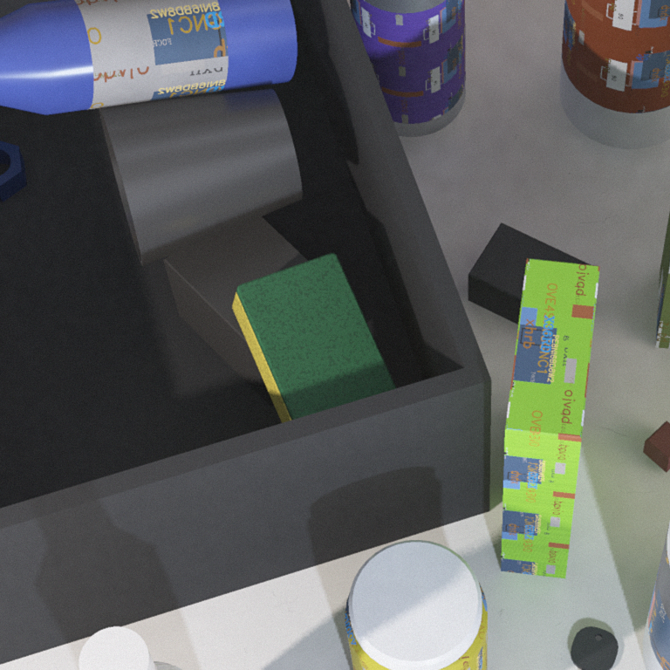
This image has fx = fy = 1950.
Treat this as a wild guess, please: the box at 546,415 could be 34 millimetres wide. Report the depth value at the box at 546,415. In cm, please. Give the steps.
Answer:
Real span ≈ 3.7 cm
Endpoints: (507, 413), (583, 422)
Apparent span = sqrt((583 - 507)^2 + (422 - 413)^2) = 77 px
Distance from the camera = focal length * real span / apparent span = 1950 * 3.7 / 77 = 93.7 cm
